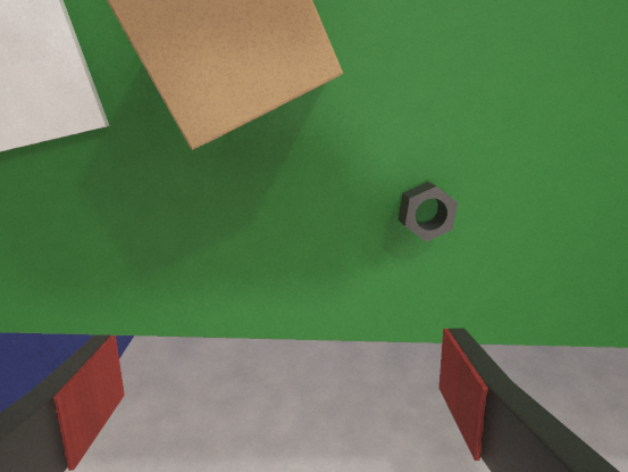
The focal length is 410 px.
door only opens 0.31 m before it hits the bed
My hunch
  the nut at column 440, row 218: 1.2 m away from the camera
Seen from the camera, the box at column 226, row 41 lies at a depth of 0.137 m.
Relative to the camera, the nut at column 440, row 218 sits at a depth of 0.219 m.
